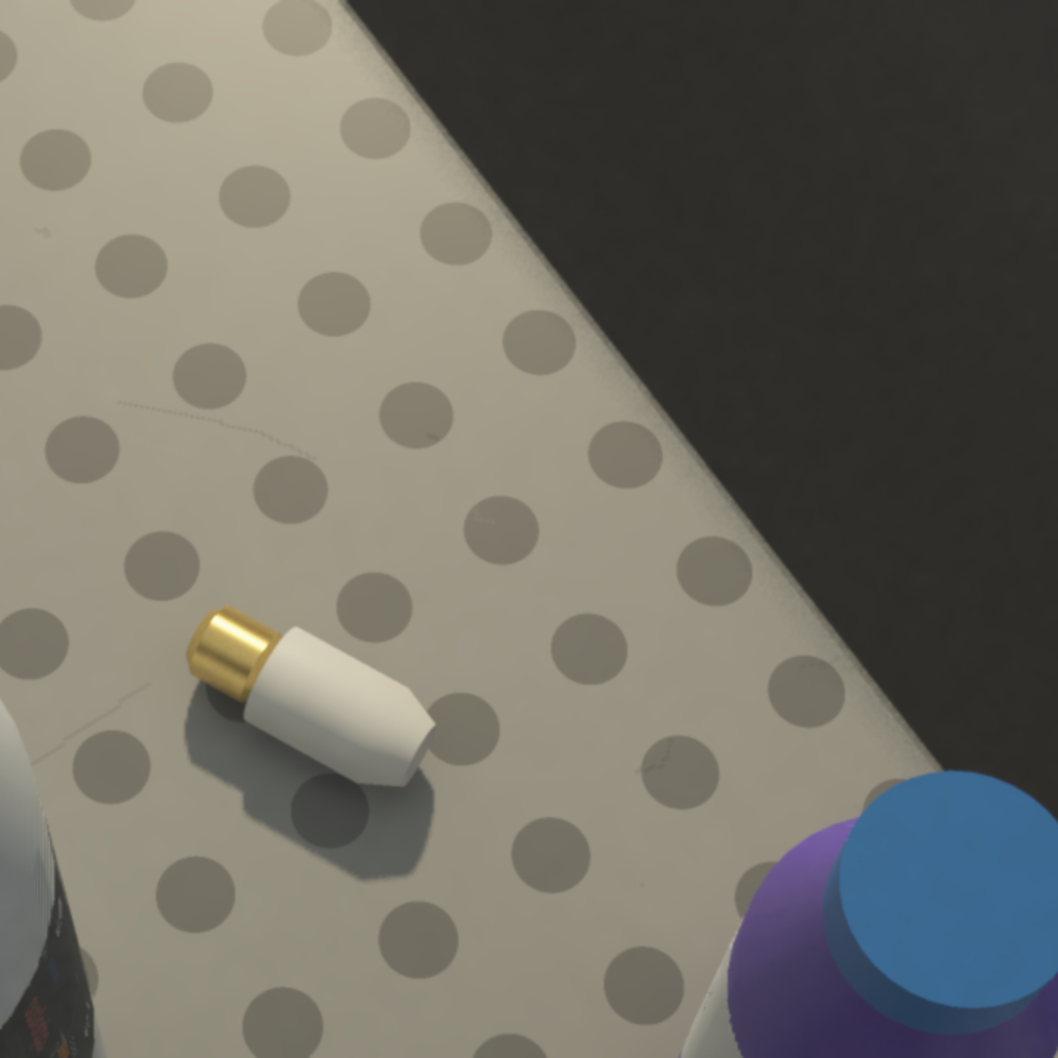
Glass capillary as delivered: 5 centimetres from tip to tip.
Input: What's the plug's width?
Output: around 1.8 centimetres
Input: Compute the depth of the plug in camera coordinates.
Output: around 48.9 centimetres
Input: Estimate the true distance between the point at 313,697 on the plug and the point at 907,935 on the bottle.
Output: around 14.9 centimetres
